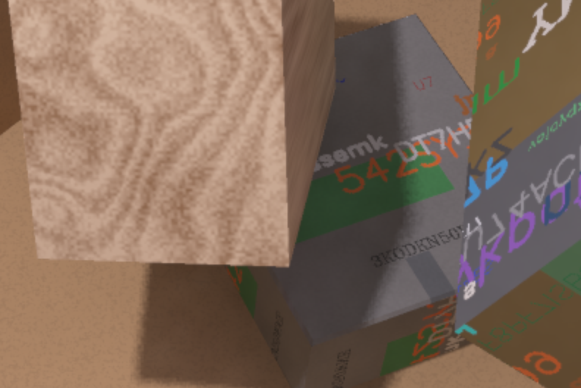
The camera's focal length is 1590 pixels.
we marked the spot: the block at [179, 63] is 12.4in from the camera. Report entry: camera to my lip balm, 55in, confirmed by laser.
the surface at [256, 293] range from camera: 16in
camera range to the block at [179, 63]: 12.4in
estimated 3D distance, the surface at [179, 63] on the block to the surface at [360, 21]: 7in
